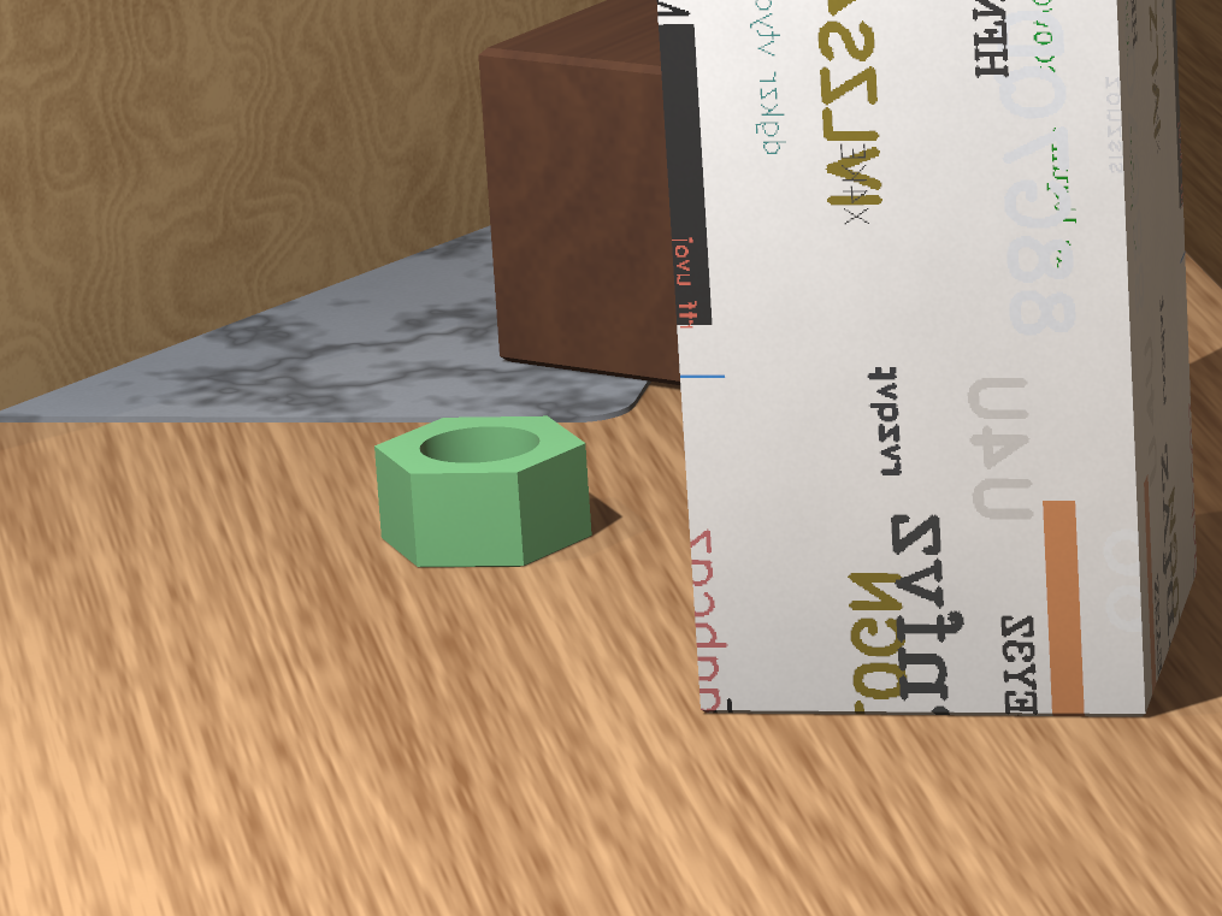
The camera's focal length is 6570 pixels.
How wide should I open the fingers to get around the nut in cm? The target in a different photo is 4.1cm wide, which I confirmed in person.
3.6cm
